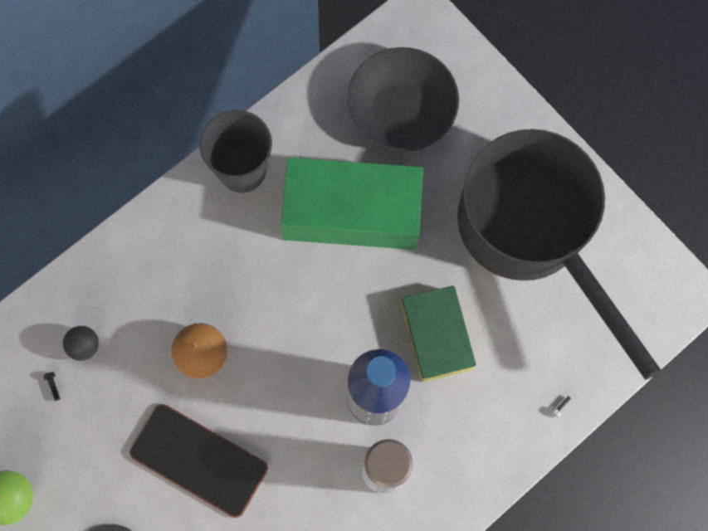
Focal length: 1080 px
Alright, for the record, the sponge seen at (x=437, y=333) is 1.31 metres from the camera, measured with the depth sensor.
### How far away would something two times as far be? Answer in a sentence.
Going by the figure you gave, it's 2.62 metres.

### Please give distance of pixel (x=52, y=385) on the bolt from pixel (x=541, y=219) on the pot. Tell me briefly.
Straight line: 0.64 metres.

